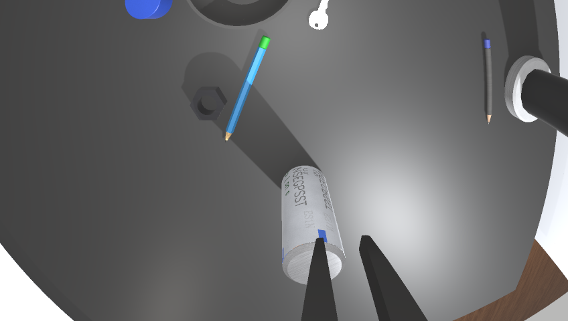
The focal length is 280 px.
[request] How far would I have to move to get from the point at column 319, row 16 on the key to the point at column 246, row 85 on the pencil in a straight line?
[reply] ~10.1 cm
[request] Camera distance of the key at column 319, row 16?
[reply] ~24.8 cm
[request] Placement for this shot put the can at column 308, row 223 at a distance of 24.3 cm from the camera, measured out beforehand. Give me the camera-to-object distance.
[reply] 24.3 cm
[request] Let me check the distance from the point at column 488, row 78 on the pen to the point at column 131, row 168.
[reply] ~48.3 cm
